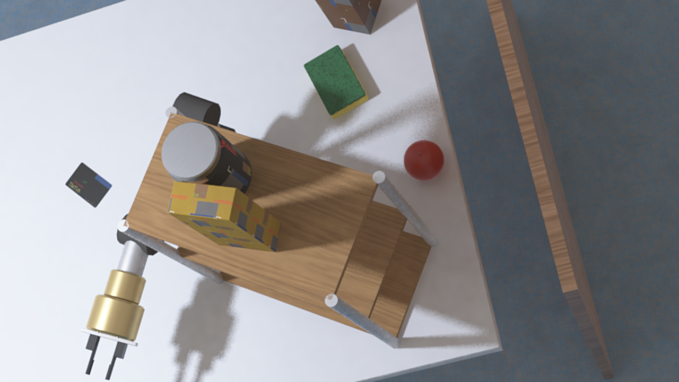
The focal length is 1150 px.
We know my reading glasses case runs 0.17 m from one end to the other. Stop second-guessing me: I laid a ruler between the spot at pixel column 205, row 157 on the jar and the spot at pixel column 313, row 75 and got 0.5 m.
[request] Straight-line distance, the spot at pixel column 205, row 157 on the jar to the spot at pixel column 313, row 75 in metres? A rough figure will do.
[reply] 0.5 m
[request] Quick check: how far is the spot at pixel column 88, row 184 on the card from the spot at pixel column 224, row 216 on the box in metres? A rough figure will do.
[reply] roughly 0.7 m
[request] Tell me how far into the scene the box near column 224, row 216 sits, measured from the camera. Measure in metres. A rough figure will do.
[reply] roughly 1.2 m
